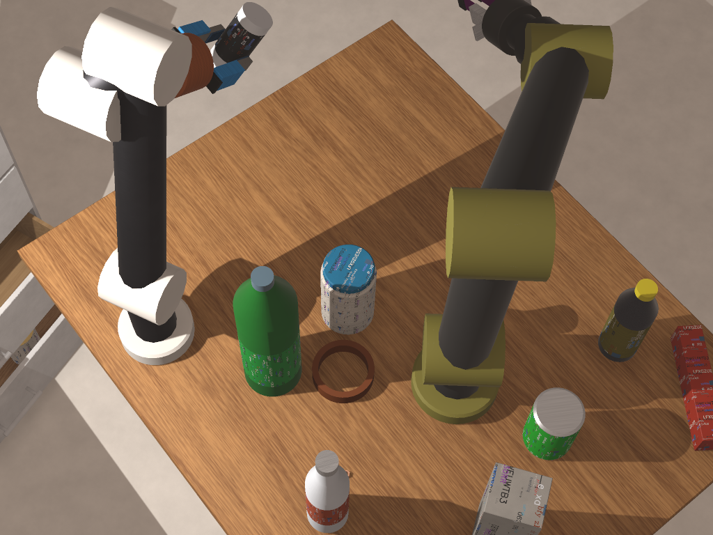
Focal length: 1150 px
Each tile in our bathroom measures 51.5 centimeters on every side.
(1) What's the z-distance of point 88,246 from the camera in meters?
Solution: 1.86 m.
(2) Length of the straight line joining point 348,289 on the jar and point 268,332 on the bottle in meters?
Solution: 0.17 m.
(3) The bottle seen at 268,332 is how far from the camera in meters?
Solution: 1.54 m.
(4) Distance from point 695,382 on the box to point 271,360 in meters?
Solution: 0.63 m.
